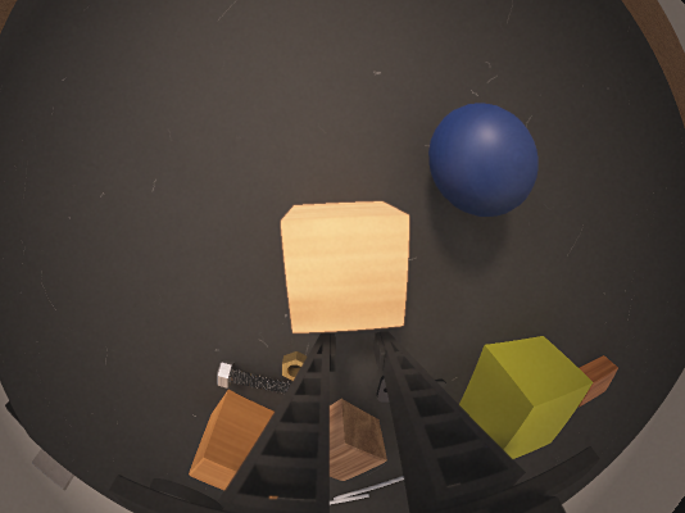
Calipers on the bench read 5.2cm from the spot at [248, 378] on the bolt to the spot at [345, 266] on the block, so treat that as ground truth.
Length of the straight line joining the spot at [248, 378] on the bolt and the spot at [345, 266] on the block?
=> 5.2cm.
